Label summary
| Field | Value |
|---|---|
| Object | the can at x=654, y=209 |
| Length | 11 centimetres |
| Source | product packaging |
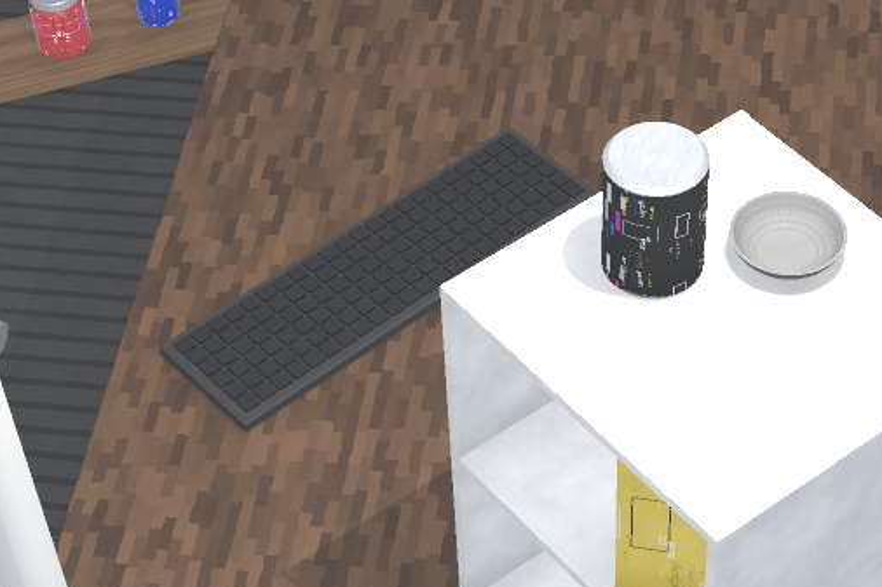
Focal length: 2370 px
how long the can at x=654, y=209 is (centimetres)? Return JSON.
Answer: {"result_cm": 11}
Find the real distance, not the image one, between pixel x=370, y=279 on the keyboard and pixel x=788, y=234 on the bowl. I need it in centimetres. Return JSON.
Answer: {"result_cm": 53}
